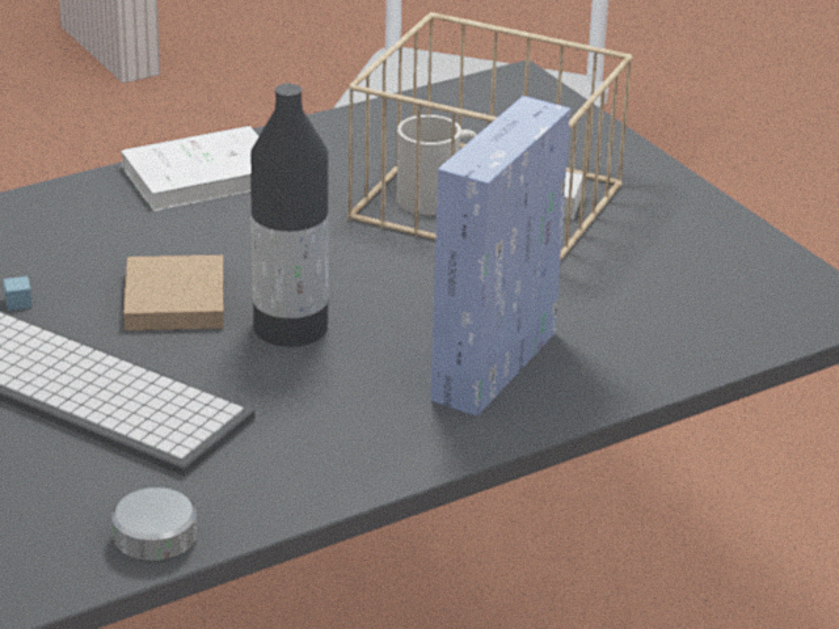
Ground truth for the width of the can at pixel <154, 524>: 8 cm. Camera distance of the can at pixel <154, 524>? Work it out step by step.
Actual span ≈ 8.0 cm (from the question)
Edges: (113, 524), (195, 524)
Span in the image = 195 - 113 = 82 px
Focal length ≈ 2160 px
Distance = focal length · actual span / span in the image = 2160 · 8.0 / 82 = 210.7 cm
